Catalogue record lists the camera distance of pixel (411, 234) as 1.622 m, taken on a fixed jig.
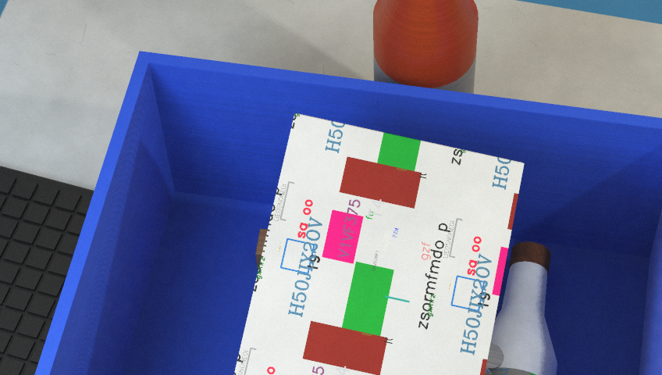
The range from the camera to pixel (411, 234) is 1.622 m.
